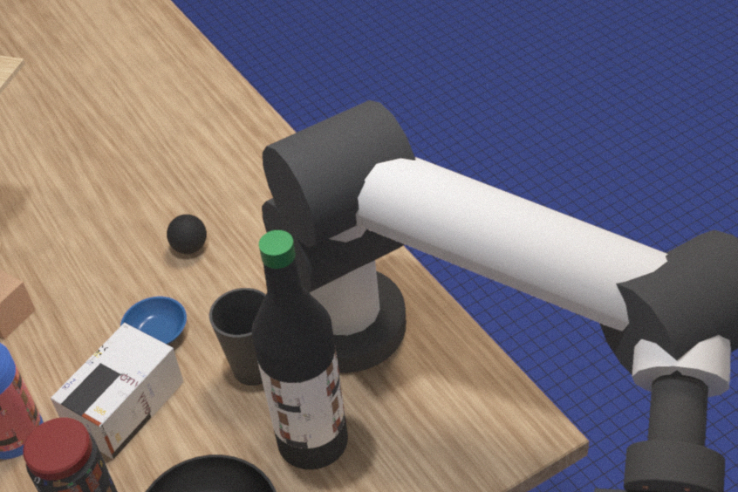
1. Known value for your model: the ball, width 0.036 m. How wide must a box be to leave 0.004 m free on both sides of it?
0.044 m
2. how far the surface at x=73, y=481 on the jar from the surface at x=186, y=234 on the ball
roughly 0.304 m
